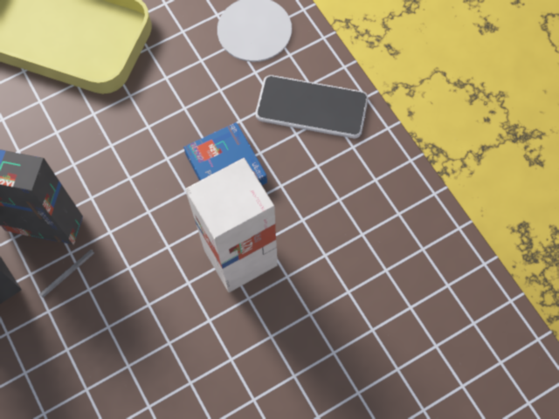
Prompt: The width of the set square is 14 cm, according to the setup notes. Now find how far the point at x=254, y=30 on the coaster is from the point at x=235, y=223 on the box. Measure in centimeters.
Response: Approx. 41.6 cm

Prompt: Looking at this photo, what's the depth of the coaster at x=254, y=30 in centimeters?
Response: Approx. 113.2 cm

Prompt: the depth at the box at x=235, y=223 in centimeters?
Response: Approx. 81.3 cm

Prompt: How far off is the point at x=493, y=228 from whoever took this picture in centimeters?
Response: Approx. 195.4 cm

